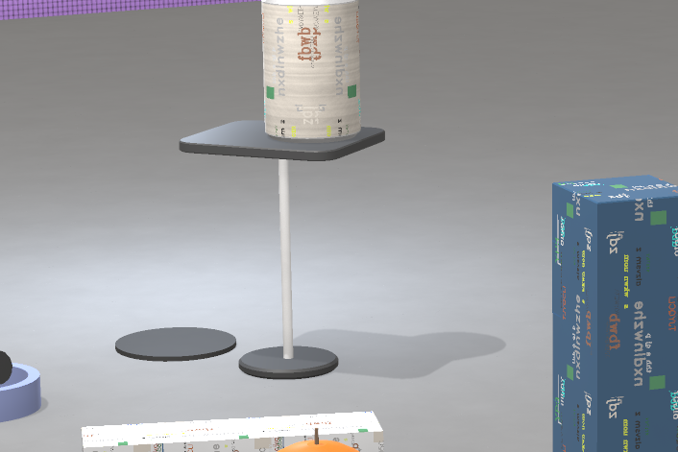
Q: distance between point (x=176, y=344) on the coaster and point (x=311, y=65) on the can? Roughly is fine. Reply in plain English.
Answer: I'd say 0.3 m.
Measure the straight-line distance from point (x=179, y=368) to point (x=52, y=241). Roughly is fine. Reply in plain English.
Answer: The distance is about 0.5 m.
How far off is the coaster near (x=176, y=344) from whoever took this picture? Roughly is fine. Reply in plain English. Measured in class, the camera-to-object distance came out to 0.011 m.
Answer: Roughly 2.2 m. The 0.011 m figure must have the wrong number or unit.
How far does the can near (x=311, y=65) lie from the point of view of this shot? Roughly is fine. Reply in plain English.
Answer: The can near (x=311, y=65) sits about 2 m away.
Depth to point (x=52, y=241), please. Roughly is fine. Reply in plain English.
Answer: 2.6 m.
